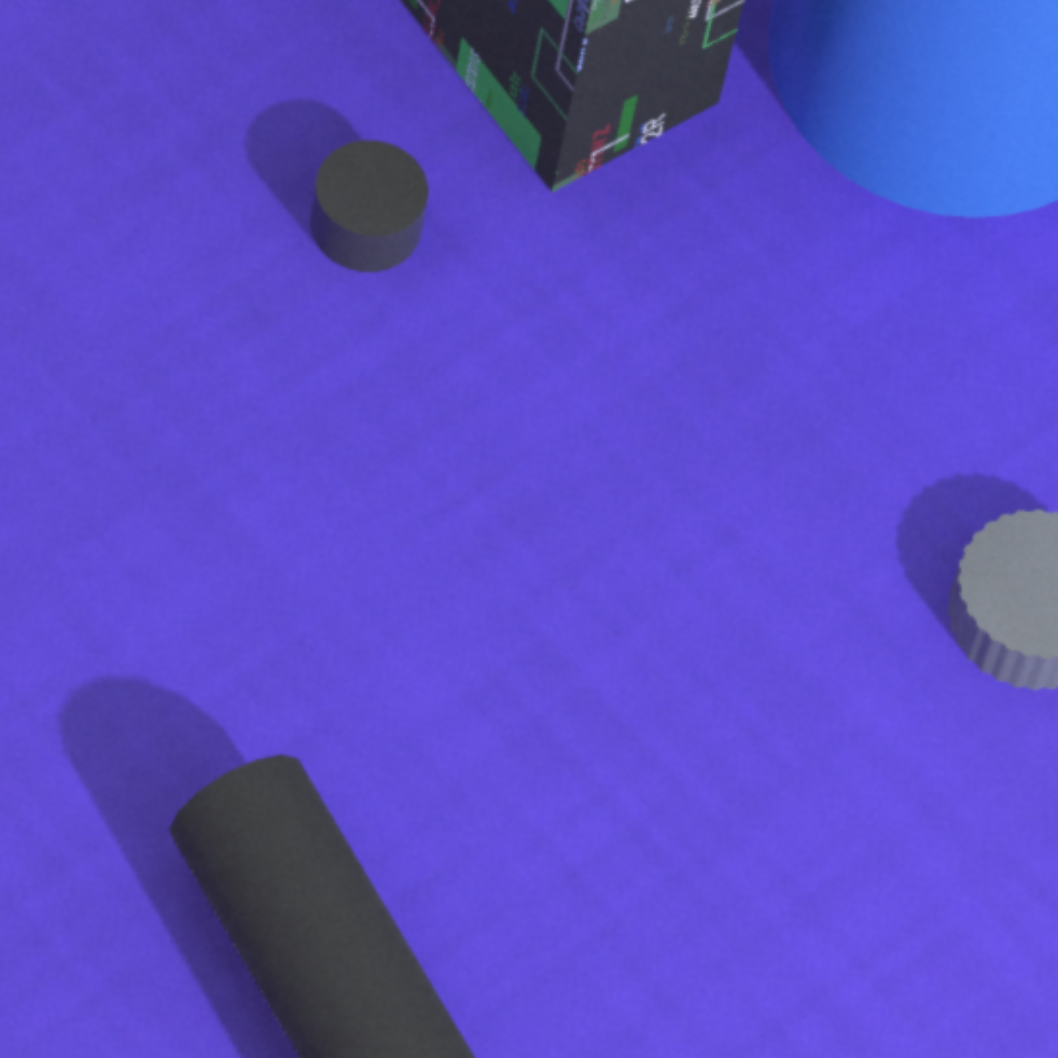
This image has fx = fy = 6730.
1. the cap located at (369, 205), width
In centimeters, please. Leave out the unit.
2
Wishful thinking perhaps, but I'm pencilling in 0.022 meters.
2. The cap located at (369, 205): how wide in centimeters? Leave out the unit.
2
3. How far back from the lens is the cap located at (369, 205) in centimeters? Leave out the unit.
117.3
